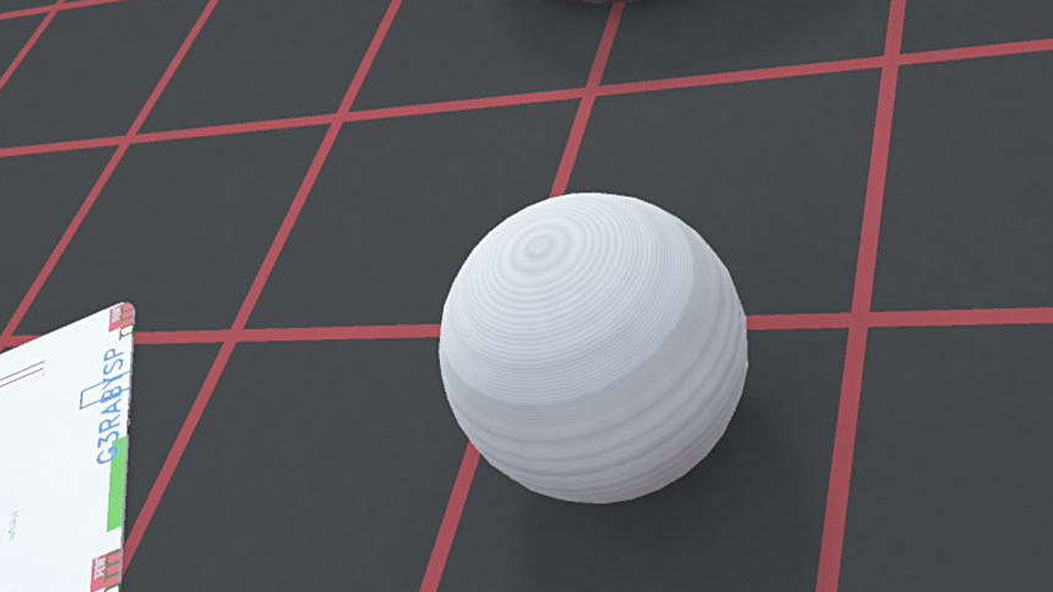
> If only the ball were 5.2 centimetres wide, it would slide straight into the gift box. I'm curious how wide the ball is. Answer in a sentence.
I'd estimate 4.1 centimetres.
